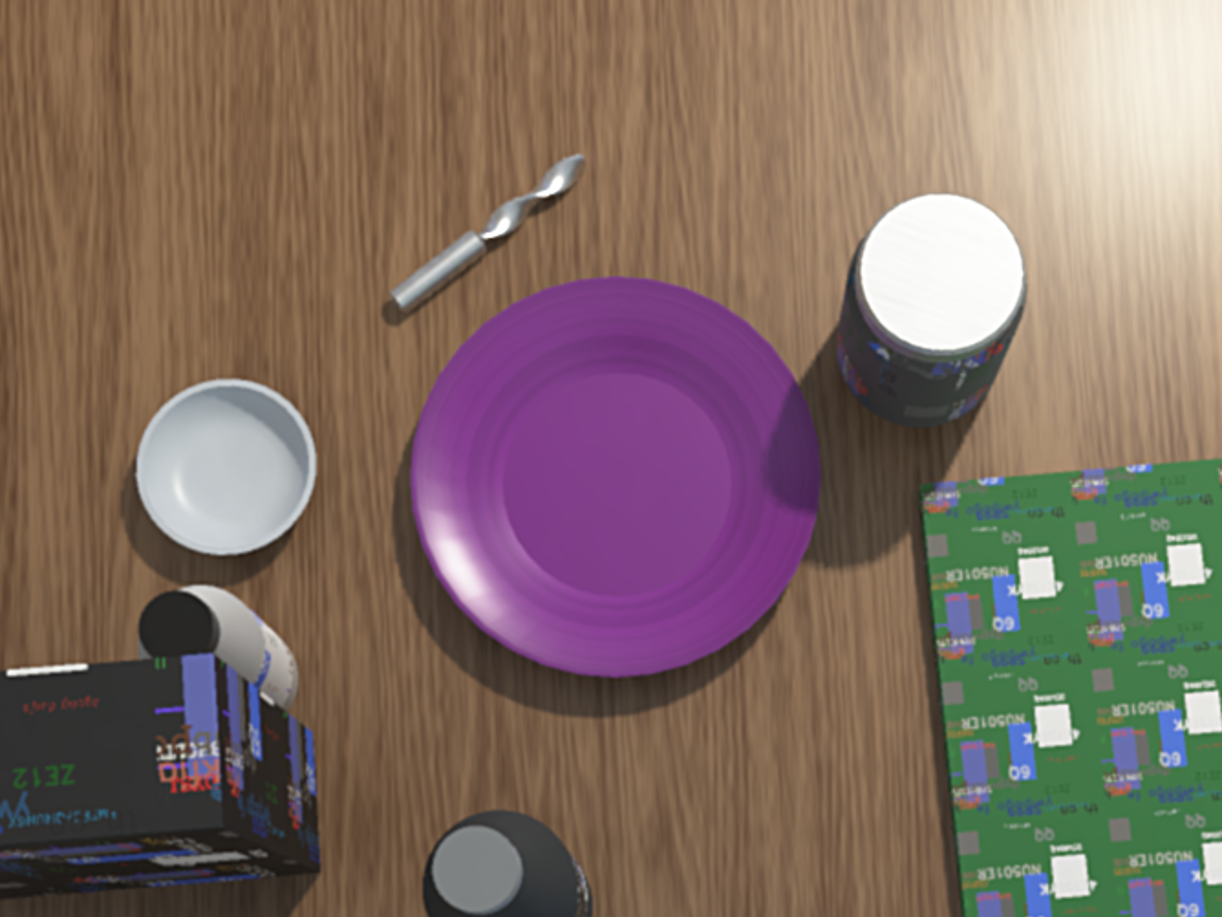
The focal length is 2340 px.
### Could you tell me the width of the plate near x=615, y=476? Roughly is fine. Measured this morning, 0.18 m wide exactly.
0.18 m

